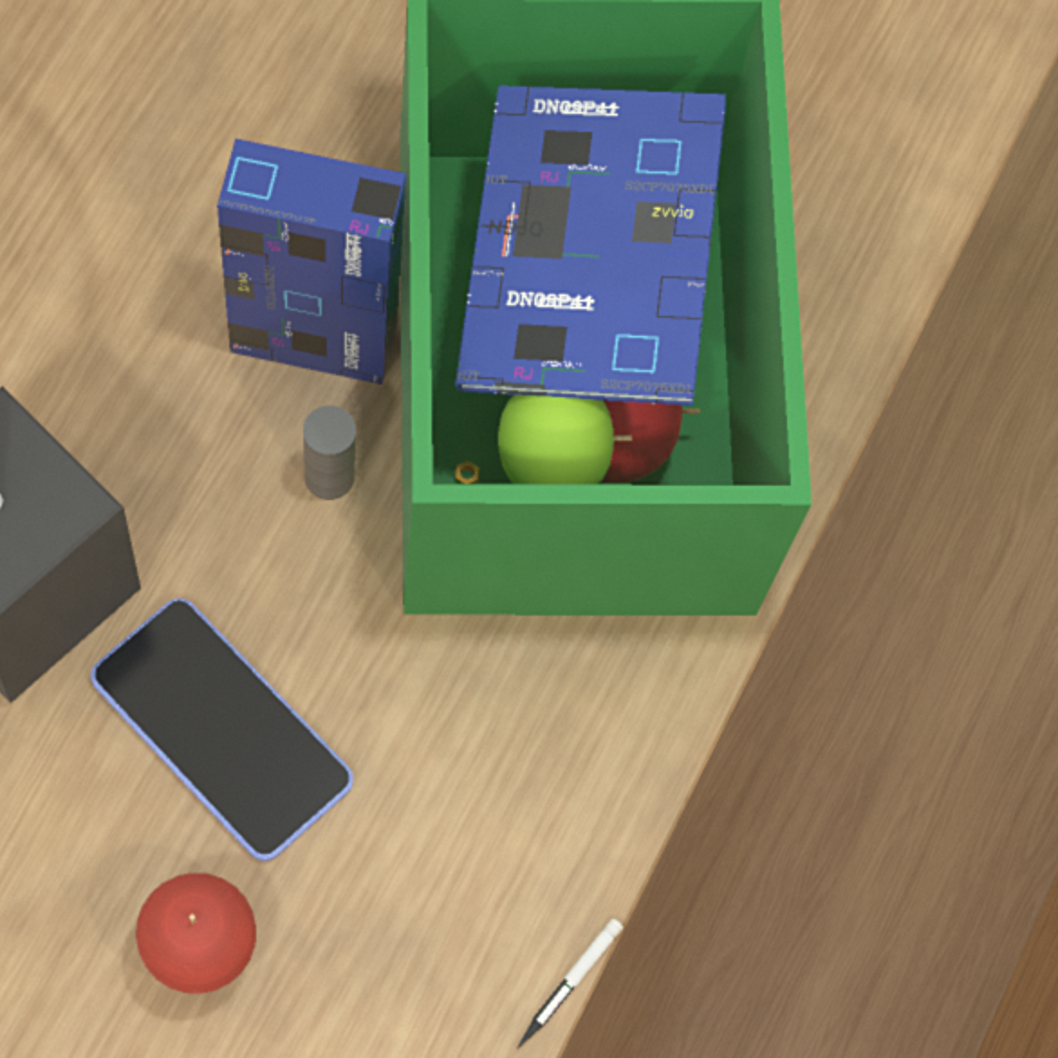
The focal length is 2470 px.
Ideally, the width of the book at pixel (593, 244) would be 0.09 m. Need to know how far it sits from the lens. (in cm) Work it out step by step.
True size ≈ 12.3 cm
Opposite edges: (479, 230), (707, 255)
Apparent size = √((707 − 479)² + (255 − 230)²) = 229 px
Distance from the camera = focal length × true size / apparent size = 2470 × 12.3 / 229 = 132.7 cm
